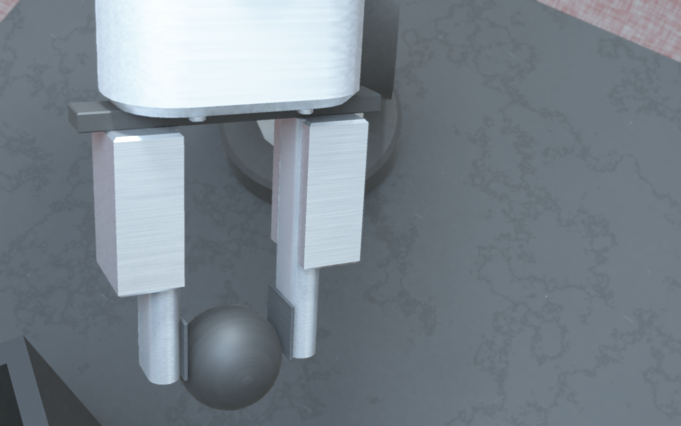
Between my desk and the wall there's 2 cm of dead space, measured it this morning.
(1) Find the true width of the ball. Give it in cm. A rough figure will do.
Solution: Roughly 3 cm
